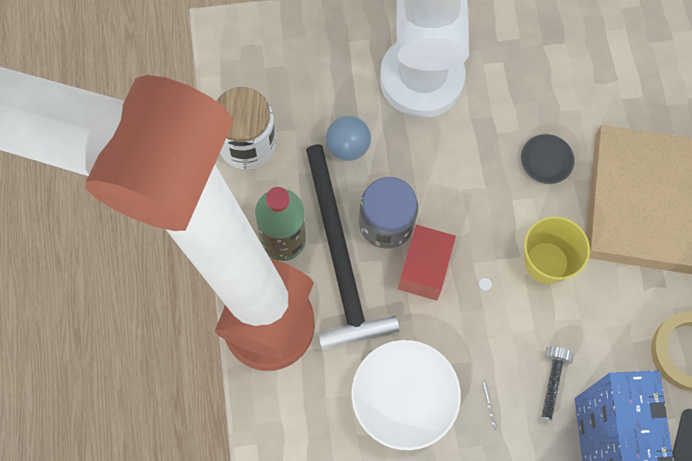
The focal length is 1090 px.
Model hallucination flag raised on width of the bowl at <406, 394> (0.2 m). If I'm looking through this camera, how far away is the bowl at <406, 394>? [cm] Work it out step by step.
True size: about 14.5 cm
Edge pixels: (352, 395), (460, 395)
Apparent size = 460 - 352 = 108 px
Distance = focal length * true size / apparent size = 1090 * 14.5 / 108 = 146.3 cm
